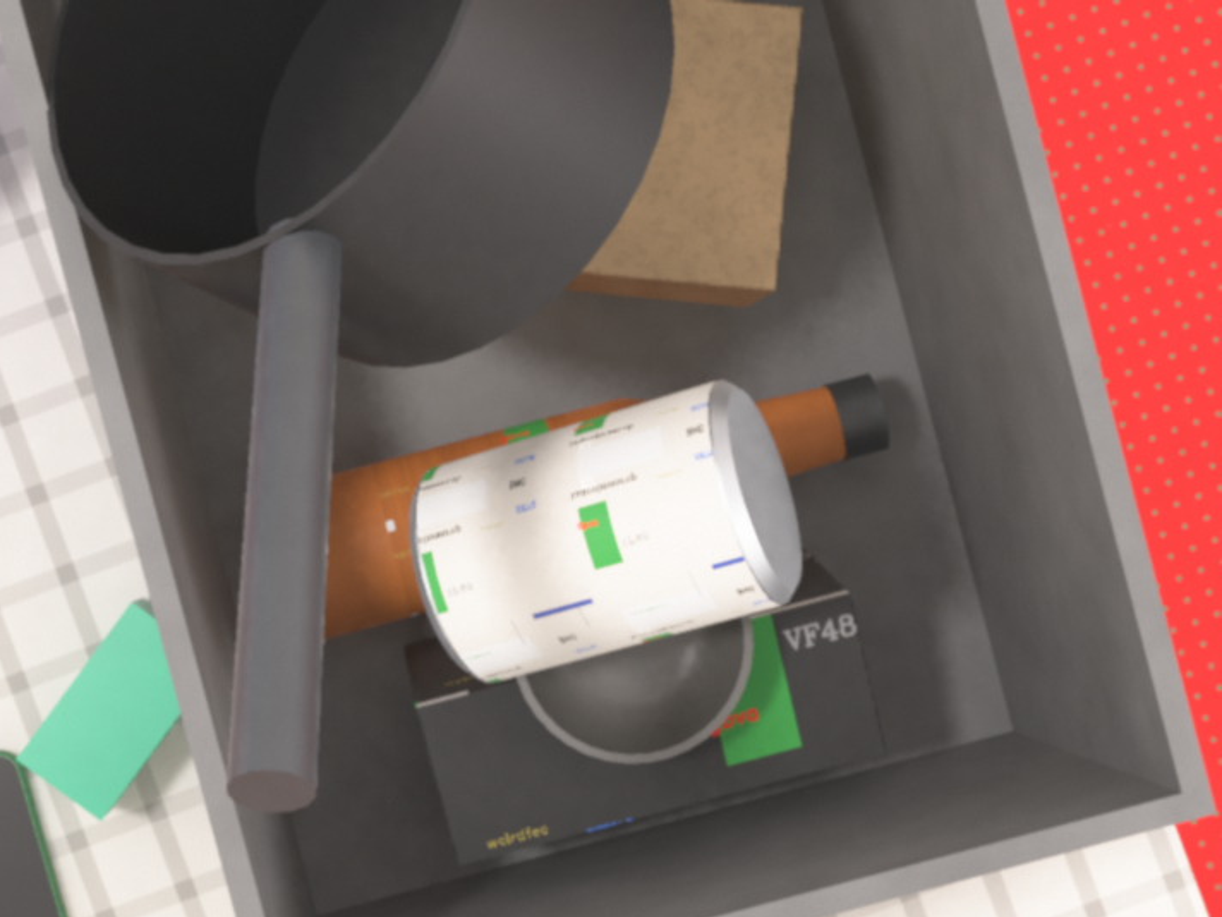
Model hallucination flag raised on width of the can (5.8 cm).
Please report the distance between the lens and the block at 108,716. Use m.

0.961

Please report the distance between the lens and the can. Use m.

0.79

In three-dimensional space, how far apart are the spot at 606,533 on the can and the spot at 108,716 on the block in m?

0.253

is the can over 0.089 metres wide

no

